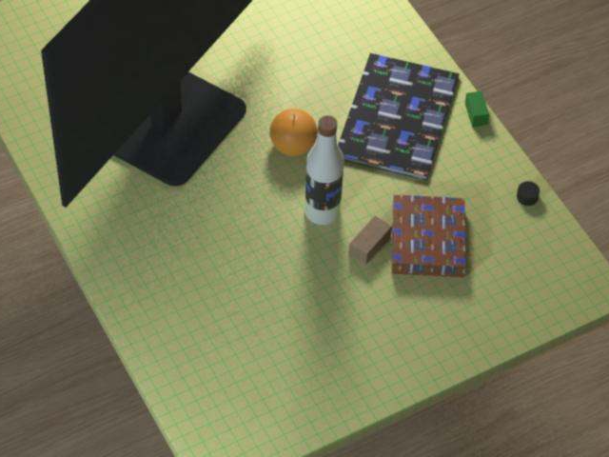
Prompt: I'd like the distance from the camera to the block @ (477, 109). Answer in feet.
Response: approximately 10.2 feet

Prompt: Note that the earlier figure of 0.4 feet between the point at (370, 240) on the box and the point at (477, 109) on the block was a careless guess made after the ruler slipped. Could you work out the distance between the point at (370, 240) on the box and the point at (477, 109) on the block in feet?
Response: approximately 1.1 feet

